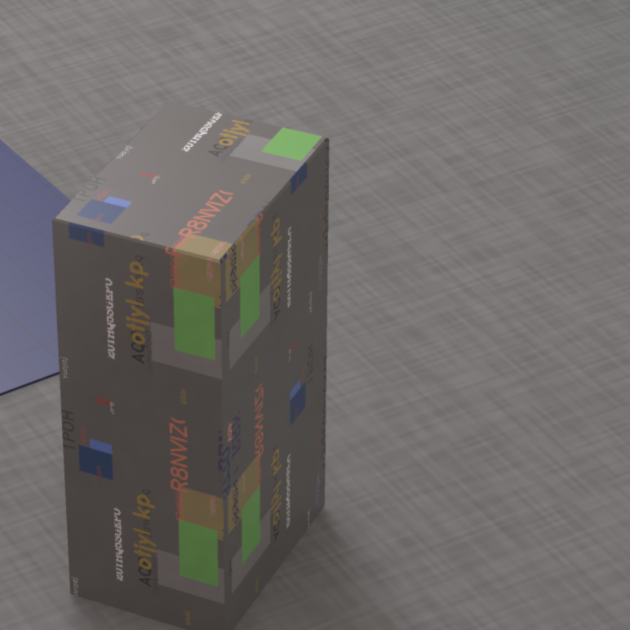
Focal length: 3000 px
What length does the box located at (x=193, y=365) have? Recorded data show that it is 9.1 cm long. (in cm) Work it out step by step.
Actual span = 9.1 cm, as given
Answer: 9.1 cm
